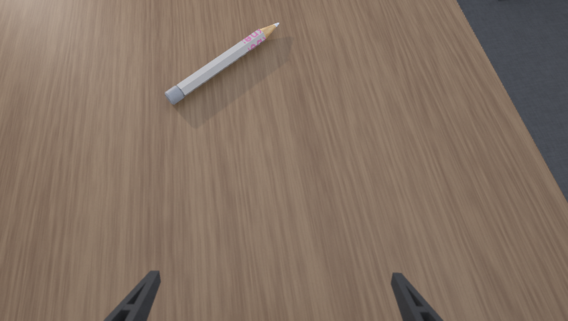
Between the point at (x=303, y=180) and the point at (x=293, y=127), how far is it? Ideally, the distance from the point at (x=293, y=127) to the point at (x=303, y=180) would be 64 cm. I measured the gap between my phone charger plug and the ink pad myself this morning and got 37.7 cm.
~3.7 cm.
